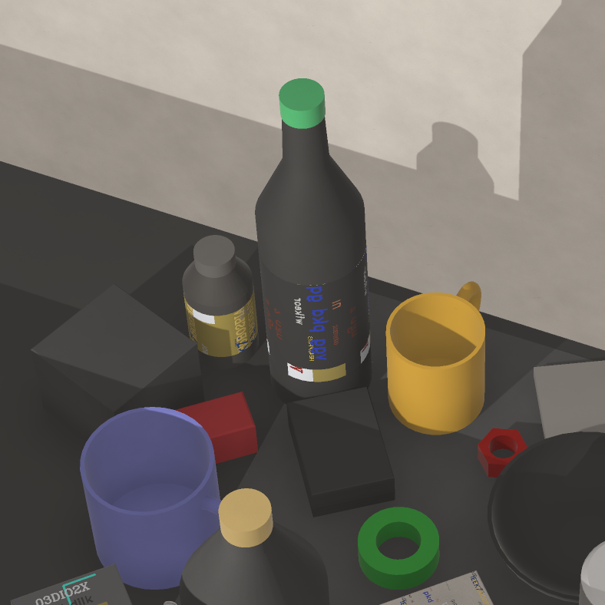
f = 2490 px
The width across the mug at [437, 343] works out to 0.07 meters.
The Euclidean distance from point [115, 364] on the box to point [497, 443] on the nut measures 0.28 meters.
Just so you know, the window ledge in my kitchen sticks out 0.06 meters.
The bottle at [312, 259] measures 0.07 meters across.
